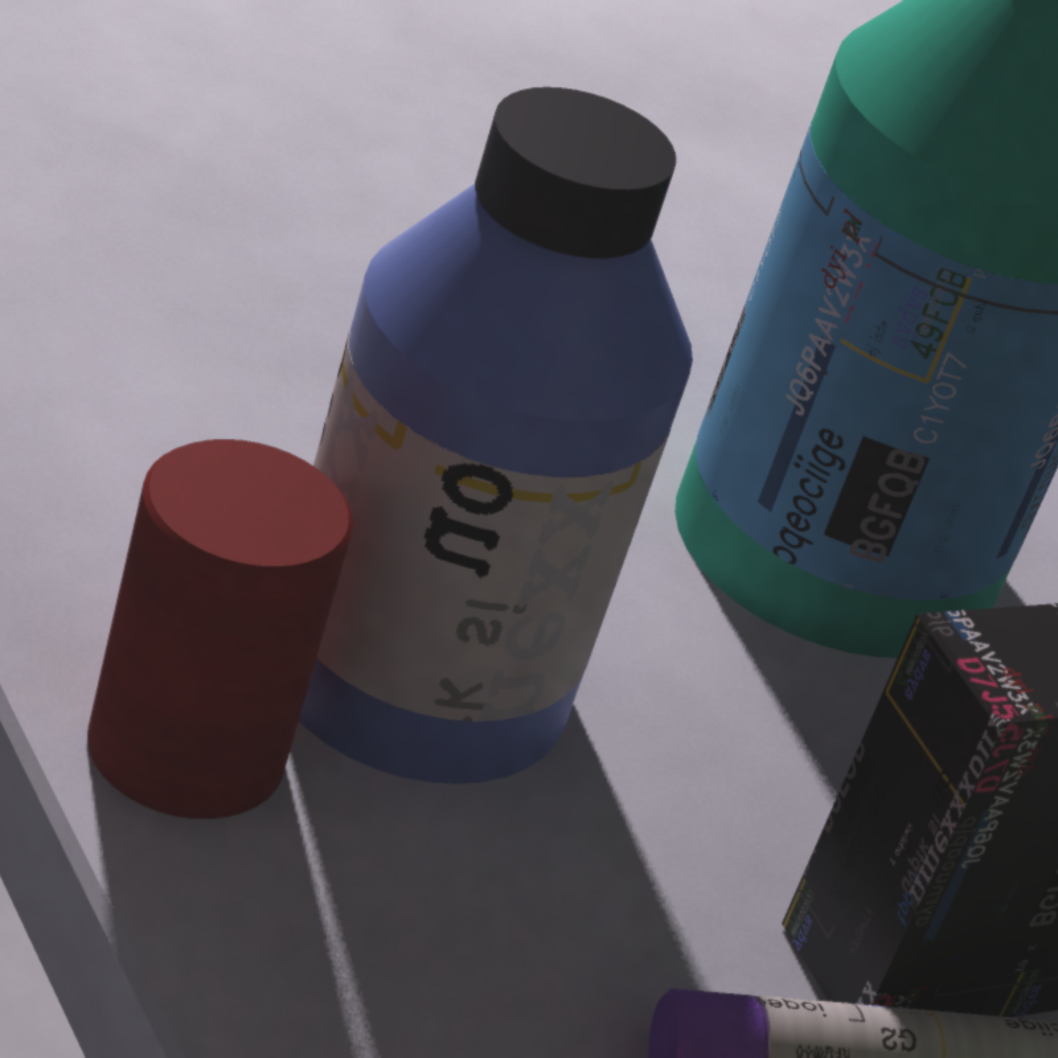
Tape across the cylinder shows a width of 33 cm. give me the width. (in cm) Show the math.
33 cm can't be right, so I'll go by the picture.
Distance from the camera ~ 47.4 cm
Edge pixels: (117, 604), (317, 654)
Size in the image = sqrt((317 - 117)**2 + (654 - 604)**2) = 206 px
Focal length ~ 2940 px
Physical size = distance from the camera * size in the image / focal length = 47.4 * 206 / 2940 = 3.3 cm
